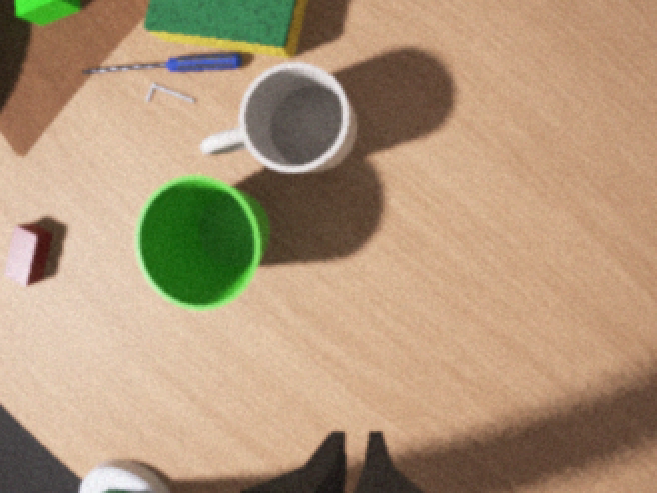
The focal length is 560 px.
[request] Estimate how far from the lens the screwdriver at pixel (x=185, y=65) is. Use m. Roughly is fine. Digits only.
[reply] 0.4
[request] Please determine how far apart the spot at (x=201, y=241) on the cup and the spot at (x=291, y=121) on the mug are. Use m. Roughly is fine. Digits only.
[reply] 0.11
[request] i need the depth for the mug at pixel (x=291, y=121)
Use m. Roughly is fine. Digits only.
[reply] 0.4
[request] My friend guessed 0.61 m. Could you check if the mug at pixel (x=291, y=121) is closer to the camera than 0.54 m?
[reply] Yep
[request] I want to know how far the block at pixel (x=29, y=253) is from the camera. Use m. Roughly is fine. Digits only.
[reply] 0.42
